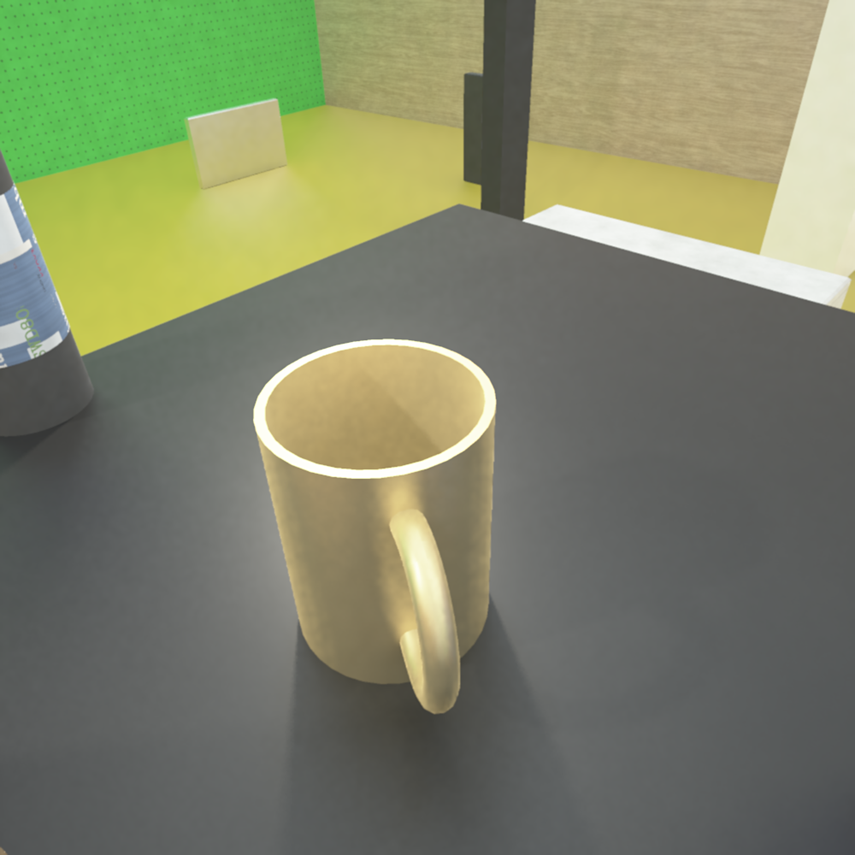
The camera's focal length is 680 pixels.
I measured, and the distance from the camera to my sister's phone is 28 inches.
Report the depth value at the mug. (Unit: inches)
7.2
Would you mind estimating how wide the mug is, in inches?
2.6
